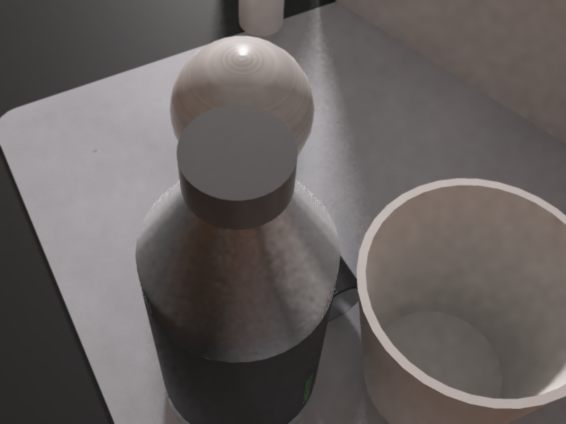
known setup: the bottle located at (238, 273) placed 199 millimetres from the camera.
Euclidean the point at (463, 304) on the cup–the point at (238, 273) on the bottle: 153 millimetres
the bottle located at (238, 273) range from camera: 199 millimetres
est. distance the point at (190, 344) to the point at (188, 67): 155 millimetres
